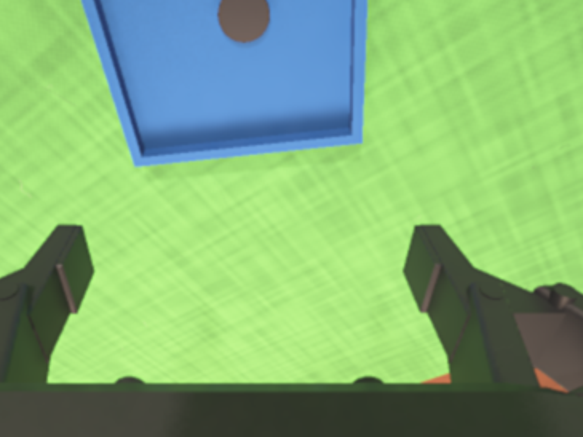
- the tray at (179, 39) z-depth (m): 0.165
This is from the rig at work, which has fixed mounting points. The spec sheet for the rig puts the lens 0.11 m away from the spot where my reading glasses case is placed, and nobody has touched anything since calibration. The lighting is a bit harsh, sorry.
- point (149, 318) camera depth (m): 0.268
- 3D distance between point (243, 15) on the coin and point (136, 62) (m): 0.047
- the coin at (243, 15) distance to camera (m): 0.16
